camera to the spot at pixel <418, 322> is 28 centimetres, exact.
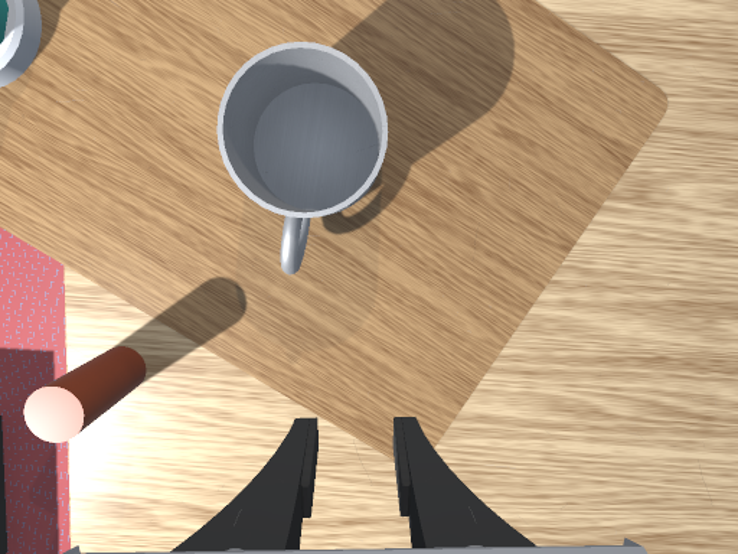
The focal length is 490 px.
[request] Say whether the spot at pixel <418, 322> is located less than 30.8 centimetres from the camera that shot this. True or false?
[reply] true
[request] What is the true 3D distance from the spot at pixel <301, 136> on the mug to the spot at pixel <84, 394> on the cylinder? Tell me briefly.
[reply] It comes to 16.5 centimetres.
